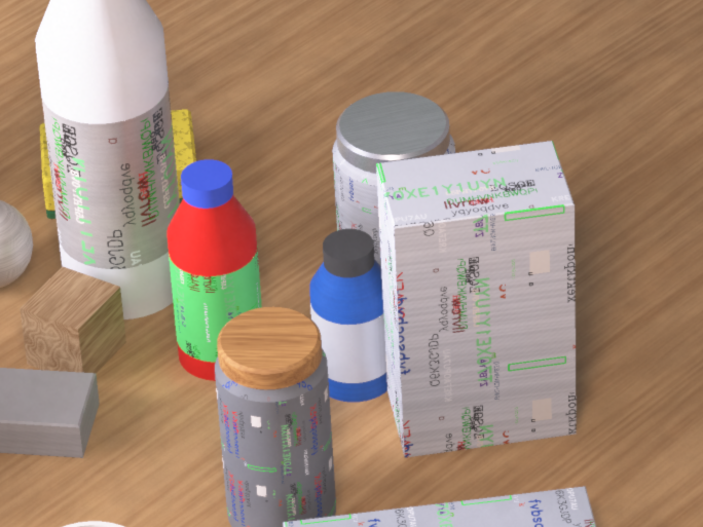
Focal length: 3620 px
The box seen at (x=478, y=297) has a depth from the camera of 2.05 m.
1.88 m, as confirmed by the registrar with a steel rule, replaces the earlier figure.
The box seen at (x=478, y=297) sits 1.88 m from the camera.
